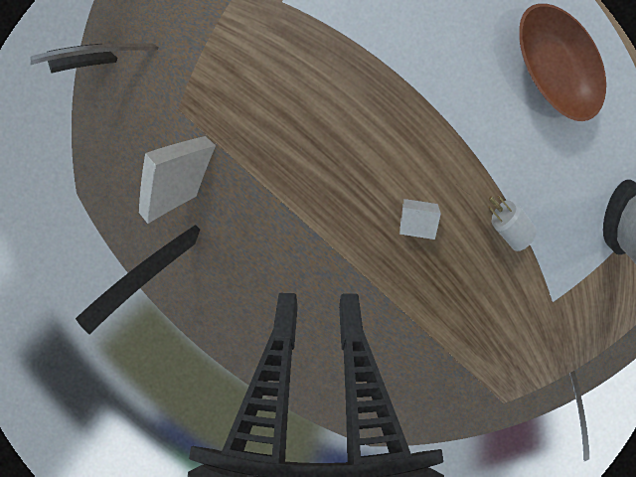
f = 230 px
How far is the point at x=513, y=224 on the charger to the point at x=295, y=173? 21 centimeters
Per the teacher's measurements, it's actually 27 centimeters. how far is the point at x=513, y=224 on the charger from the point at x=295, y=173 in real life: 27 centimeters
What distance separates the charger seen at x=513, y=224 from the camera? 17.9 centimeters
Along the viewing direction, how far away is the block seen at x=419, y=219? 23.8 centimeters
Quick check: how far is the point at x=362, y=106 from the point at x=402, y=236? 16.8 centimeters
